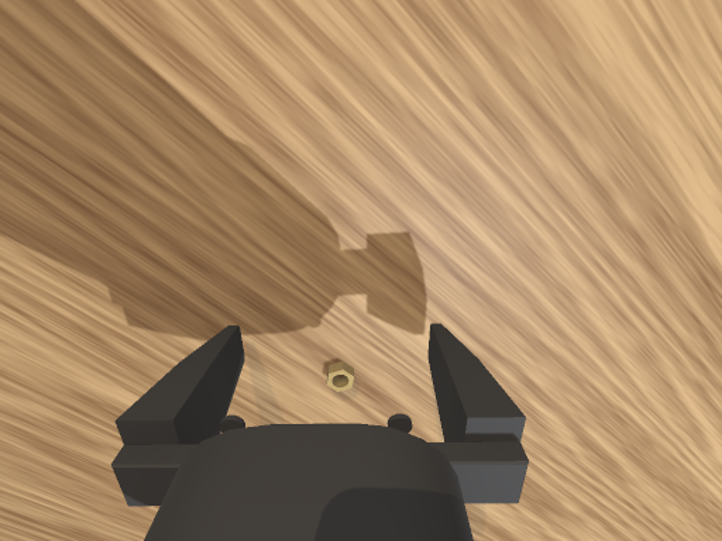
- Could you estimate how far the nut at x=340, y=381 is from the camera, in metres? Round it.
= 0.15
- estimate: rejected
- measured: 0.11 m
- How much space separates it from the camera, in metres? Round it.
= 0.11
